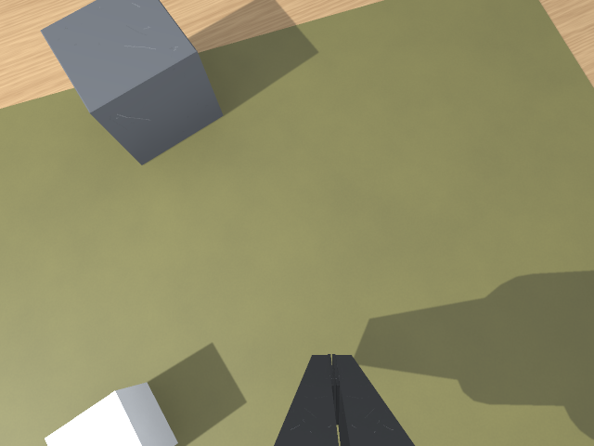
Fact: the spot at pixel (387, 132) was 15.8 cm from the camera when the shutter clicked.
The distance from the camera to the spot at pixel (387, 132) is 15.8 cm.
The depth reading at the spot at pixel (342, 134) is 15.9 cm.
